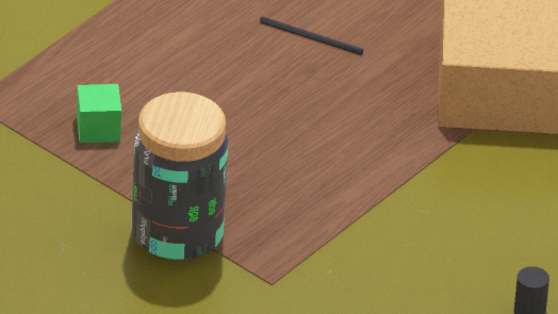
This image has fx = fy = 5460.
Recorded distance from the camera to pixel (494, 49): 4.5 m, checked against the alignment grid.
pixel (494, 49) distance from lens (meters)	4.5
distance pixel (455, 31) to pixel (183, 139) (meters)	0.31
